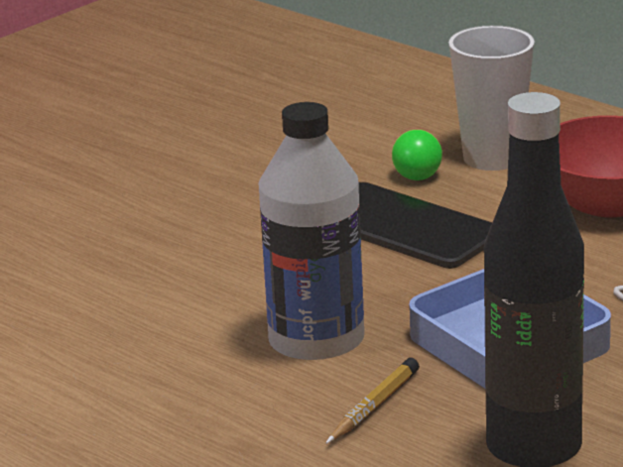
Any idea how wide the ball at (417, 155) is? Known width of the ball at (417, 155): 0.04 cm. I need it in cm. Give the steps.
0.04 cm can't be right, so I'll go by the picture.
Depth: about 159.7 cm
Edges: (392, 155), (441, 155)
Size in pixels = 441 - 392 = 49 px
Focal length: about 2050 px
True size = depth * size in pixels / focal length = 159.7 * 49 / 2050 = 3.8 cm
